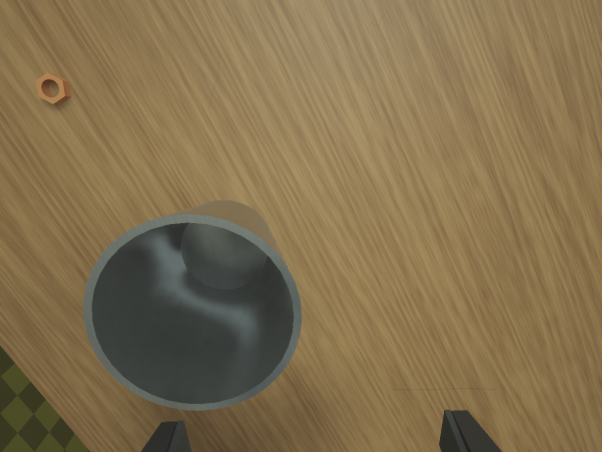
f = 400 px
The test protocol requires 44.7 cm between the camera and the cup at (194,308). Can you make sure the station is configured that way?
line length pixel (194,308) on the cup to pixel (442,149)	15.9 cm
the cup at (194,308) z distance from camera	20.6 cm
